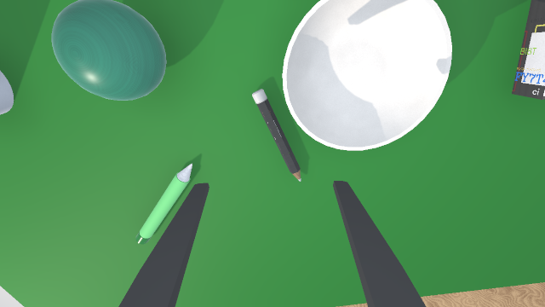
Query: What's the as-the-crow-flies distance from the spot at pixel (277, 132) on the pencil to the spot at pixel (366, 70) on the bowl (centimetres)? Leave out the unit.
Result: 8.9
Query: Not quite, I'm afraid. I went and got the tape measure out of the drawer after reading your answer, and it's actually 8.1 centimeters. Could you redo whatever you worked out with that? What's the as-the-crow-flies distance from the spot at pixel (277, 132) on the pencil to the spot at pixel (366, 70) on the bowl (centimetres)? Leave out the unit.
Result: 8.1
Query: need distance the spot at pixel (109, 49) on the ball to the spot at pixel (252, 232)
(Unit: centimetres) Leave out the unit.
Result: 19.8
